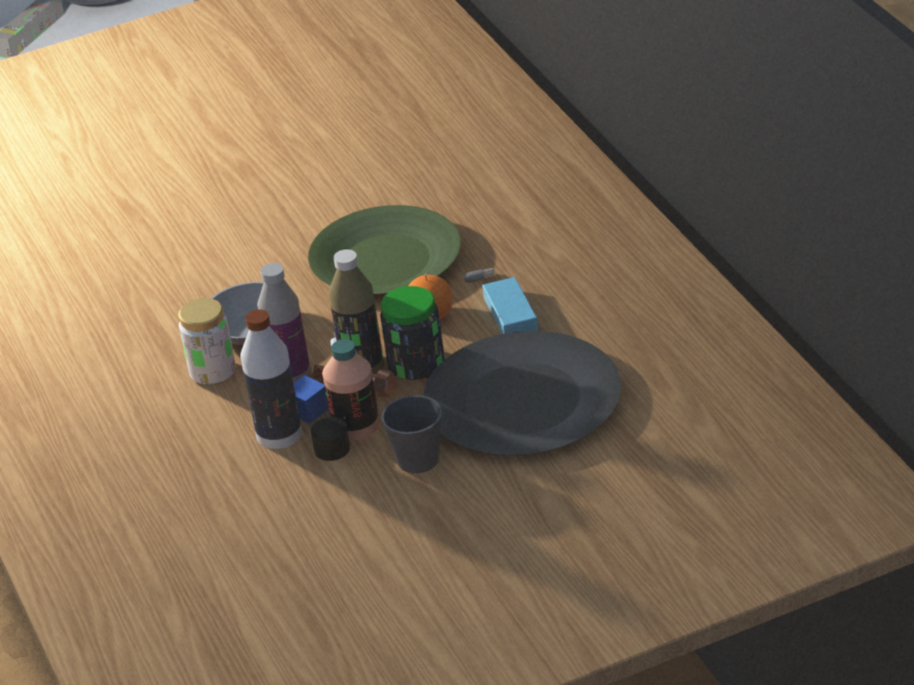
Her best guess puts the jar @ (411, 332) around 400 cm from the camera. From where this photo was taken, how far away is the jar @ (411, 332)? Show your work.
Real size ≈ 7.6 cm
Opposite edges: (383, 336), (440, 328)
Size in the image = √((440 − 383)² + (336 − 328)²) = 58 px
Focal length ≈ 2550 px
Depth = focal length × real size / size in the image = 2550 × 7.6 / 58 = 334.1 cm
